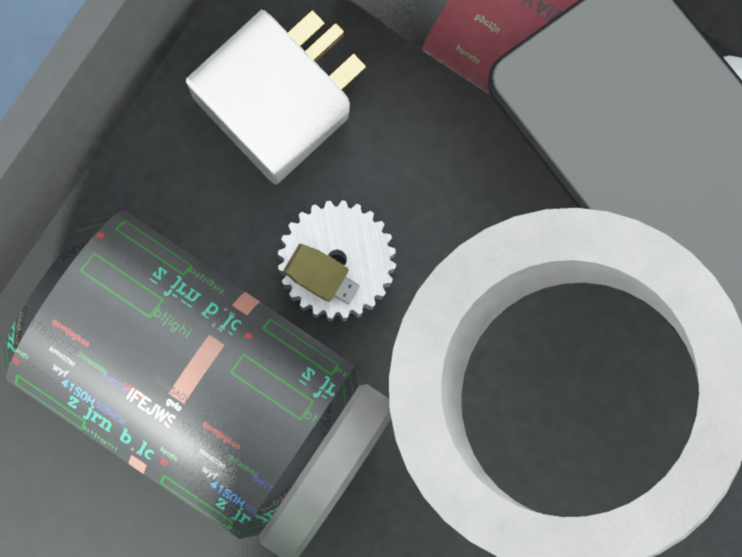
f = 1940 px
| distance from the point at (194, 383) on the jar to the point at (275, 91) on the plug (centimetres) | 10.8 |
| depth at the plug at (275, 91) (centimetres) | 67.6 |
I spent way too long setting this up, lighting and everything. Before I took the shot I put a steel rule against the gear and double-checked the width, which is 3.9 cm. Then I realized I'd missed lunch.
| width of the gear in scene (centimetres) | 3.9 |
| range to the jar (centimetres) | 64.4 |
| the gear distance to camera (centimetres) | 70 |
